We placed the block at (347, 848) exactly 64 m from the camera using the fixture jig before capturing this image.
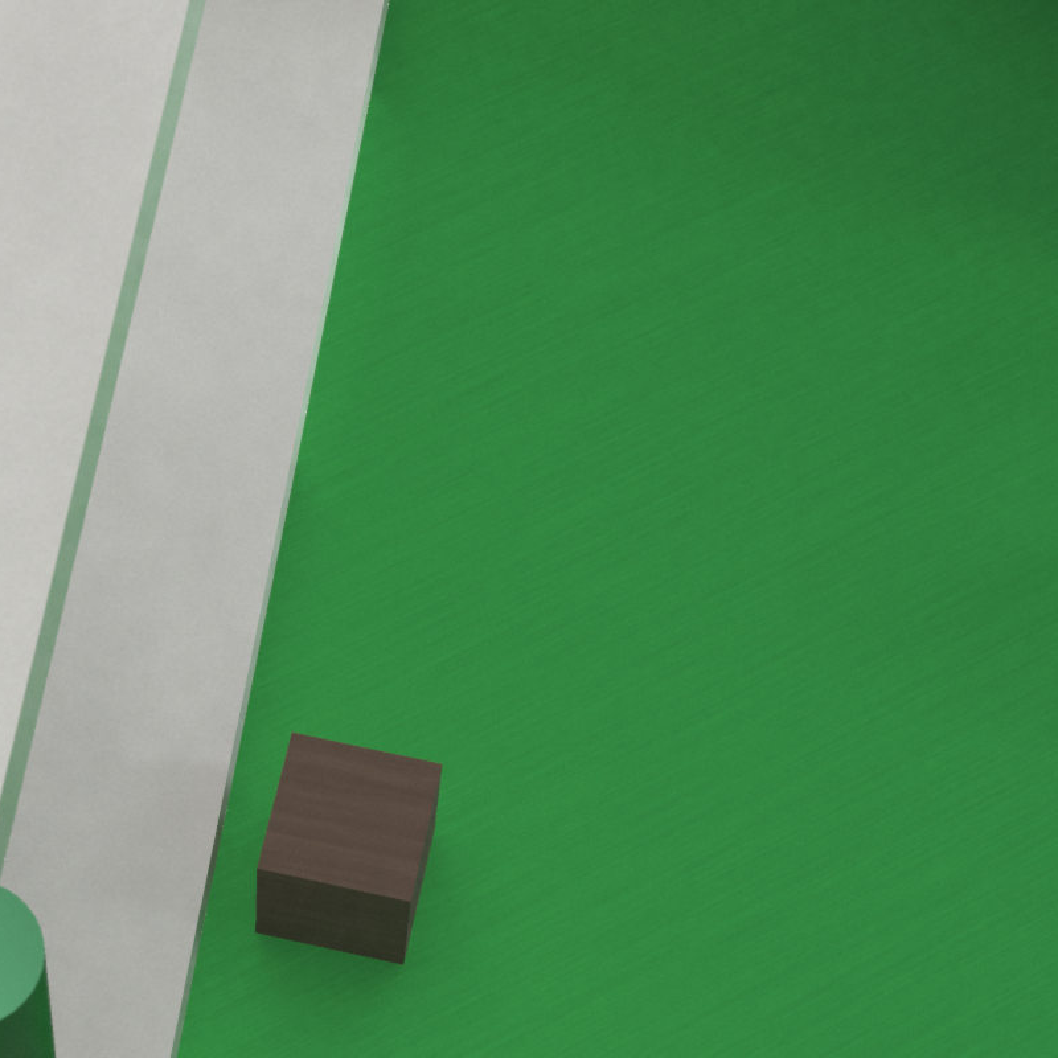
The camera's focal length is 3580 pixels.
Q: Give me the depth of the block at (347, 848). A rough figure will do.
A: It looks closer to 64 cm, so I'd double-check that 64 m.
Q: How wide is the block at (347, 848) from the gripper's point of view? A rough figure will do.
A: 3 cm
